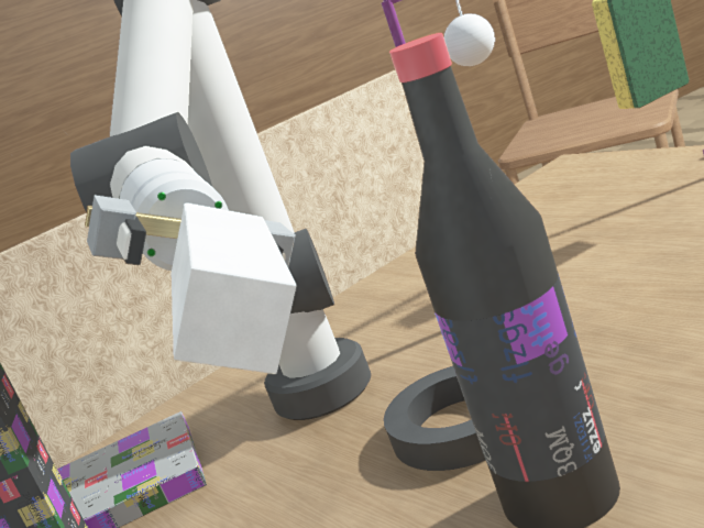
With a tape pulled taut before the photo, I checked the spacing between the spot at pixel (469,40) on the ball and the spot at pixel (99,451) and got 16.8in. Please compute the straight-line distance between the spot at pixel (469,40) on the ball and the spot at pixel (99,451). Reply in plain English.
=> The segment joining the spot at pixel (469,40) on the ball and the spot at pixel (99,451) has a length of 16.8in.
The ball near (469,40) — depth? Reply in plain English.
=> The ball near (469,40) sits 25.4in from the camera.
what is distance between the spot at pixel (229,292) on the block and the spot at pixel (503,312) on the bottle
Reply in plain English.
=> Going straight from the spot at pixel (229,292) on the block to the spot at pixel (503,312) on the bottle covers 5.8in.
